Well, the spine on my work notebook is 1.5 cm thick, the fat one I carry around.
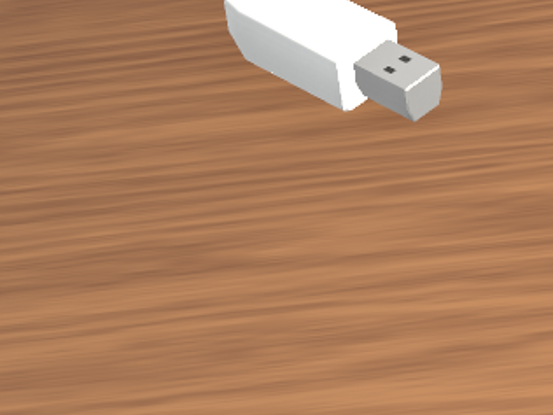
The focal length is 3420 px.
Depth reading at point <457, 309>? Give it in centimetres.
~51.2cm.
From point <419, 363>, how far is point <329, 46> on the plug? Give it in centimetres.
~6.7cm.
